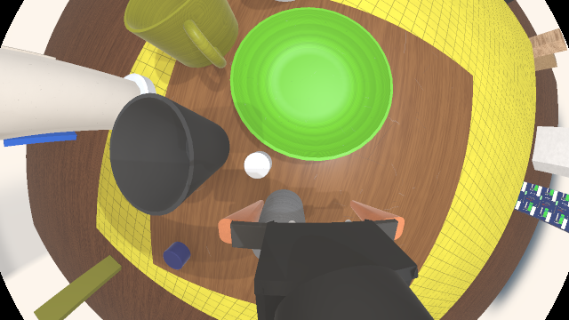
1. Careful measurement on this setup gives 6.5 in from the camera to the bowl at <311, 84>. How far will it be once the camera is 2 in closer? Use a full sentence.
Going by the figure you gave, it's 4.5 in.
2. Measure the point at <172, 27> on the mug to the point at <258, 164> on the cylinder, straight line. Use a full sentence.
The straight-line distance between the point at <172, 27> on the mug and the point at <258, 164> on the cylinder is 5.1 in.
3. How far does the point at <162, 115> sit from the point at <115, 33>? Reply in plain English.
Straight-line distance, the point at <115, 33> to the point at <162, 115>: 60.4 in.
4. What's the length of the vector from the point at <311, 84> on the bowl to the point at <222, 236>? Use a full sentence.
The straight-line distance between the point at <311, 84> on the bowl and the point at <222, 236> is 5.7 in.
